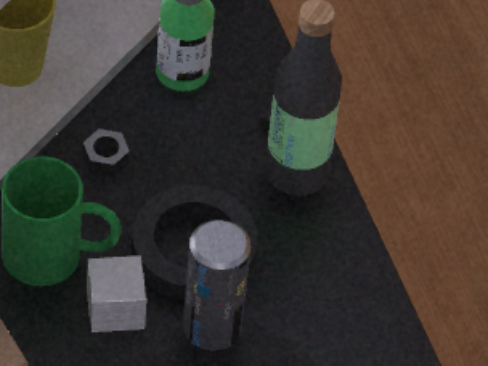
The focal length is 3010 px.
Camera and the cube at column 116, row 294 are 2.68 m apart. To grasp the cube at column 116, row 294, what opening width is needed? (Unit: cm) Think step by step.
Distance from the camera ≈ 268.0 cm (as stated)
Edges: (87, 295), (145, 292)
Span in pixels = √((145 - 87)² + (295 - 292)²) = 58 px
Physical span = distance from the camera · span in pixels / focal length = 268.0 · 58 / 3010 = 5.2 cm
